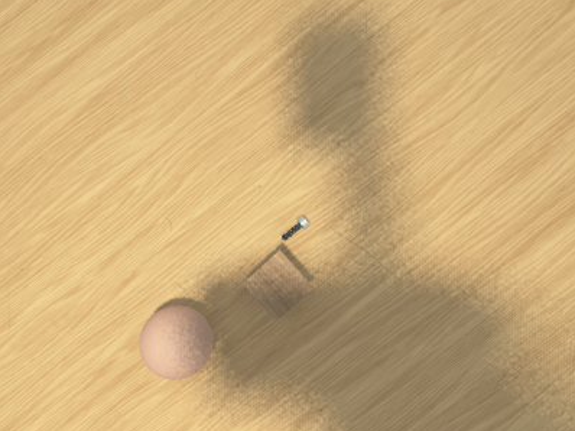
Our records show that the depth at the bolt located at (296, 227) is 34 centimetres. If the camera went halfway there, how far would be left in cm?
17 centimetres

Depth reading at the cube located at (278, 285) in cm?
30 centimetres

